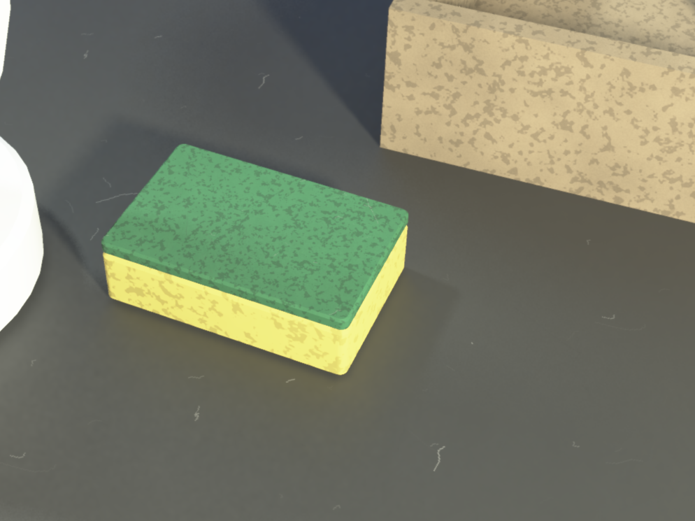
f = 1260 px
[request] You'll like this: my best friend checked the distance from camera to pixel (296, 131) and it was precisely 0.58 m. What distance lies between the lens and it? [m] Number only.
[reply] 0.58
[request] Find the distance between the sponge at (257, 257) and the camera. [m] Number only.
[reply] 0.48
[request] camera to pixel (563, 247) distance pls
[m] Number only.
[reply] 0.53
